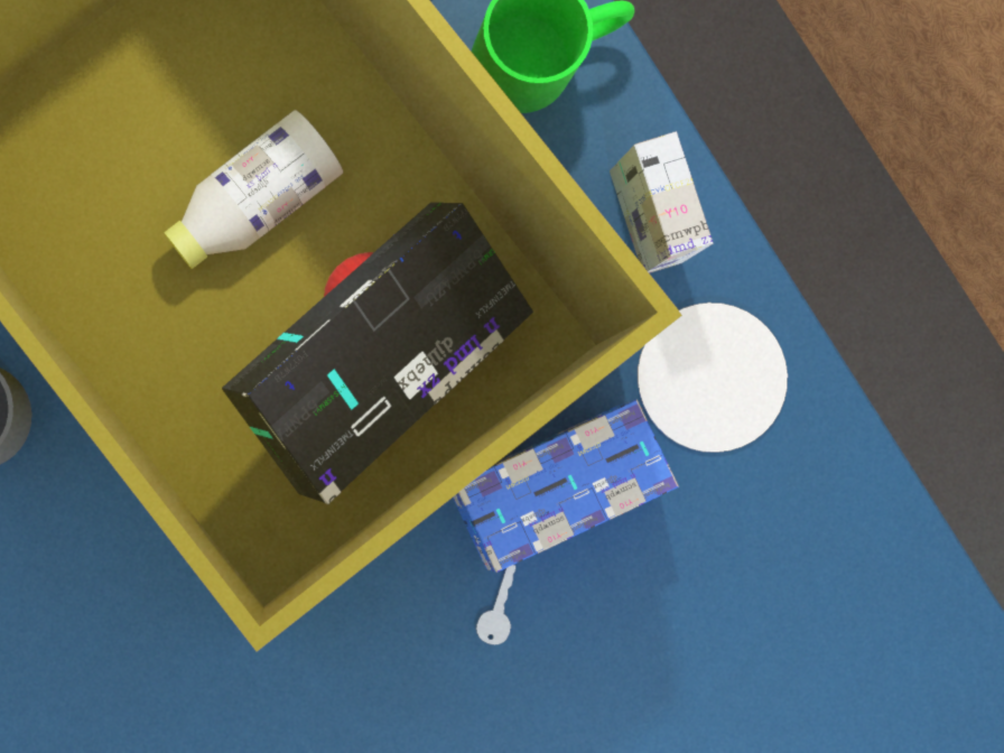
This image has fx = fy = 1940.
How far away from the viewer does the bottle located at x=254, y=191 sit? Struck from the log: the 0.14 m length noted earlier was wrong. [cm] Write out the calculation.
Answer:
Actual span ≈ 11.9 cm
Opposite edges: (177, 251), (322, 138)
Span in the image = √((322 − 177)² + (251 − 138)²) = 184 px
Distance = focal length × actual span ÷ span in the image = 1940 × 11.9 ÷ 184 = 125.5 cm
